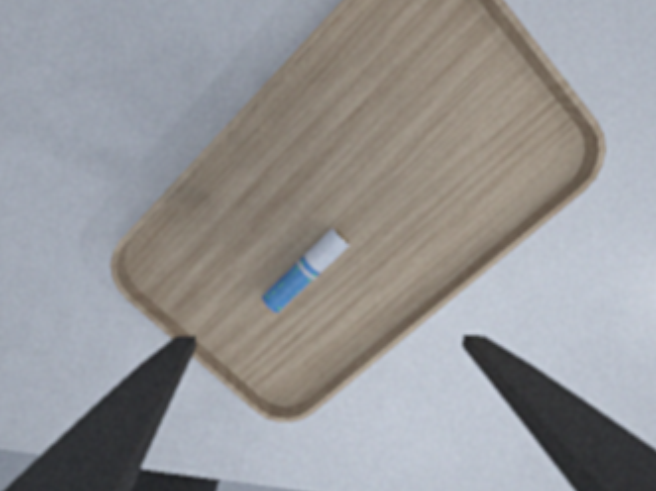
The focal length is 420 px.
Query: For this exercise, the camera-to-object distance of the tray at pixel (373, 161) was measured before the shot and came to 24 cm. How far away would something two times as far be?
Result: 48 cm
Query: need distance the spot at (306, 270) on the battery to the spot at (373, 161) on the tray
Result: 7.2 cm
